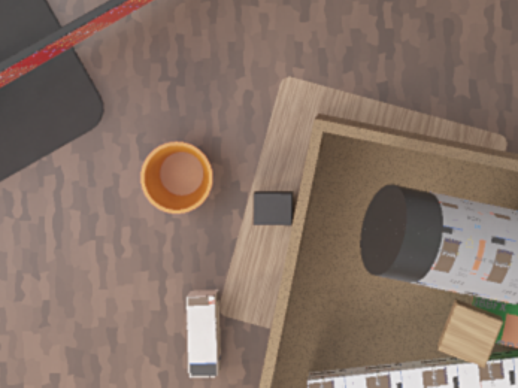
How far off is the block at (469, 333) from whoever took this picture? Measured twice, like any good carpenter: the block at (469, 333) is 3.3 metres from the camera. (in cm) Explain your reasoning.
Depth = 330.0 cm (your figure)
There's nothing to calculate: the depth is 330.0 cm.
